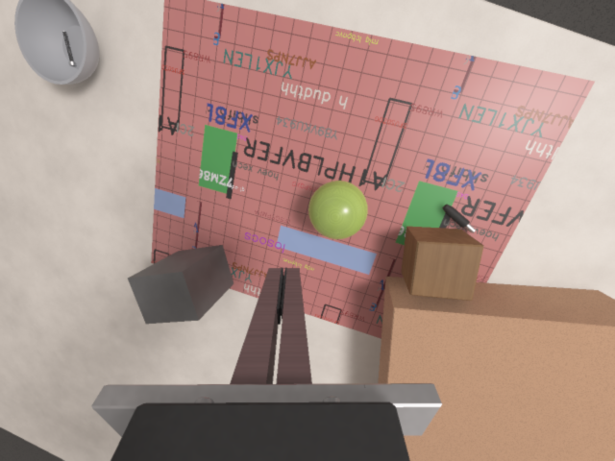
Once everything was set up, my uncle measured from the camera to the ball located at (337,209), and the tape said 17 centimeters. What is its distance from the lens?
You said it's 17 centimeters.
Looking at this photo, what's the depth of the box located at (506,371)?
The camera is 17.4 centimeters from the box located at (506,371).
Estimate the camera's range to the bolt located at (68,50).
The depth is 21.2 centimeters.
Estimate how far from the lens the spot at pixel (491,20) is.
The depth is 16.3 centimeters.
